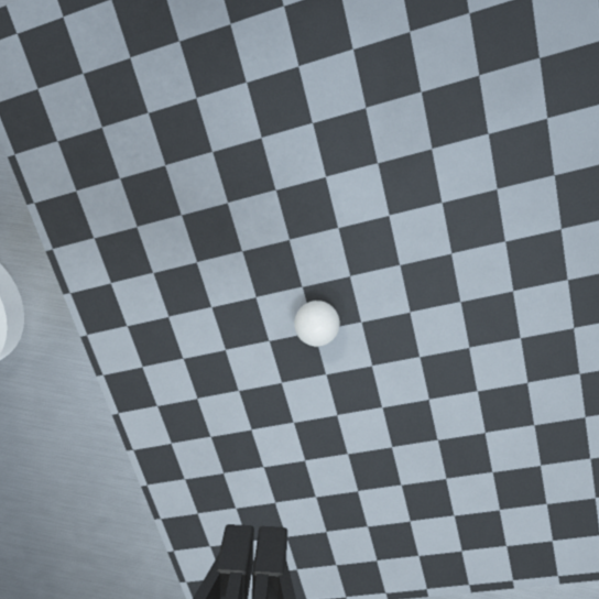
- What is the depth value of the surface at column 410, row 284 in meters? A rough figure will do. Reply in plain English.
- Maybe 0.3 meters.
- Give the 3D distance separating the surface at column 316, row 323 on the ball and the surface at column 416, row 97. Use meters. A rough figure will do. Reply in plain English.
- Roughly 0.13 meters.
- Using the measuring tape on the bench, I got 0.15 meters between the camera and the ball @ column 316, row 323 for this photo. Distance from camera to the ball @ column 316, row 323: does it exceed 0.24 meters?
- no
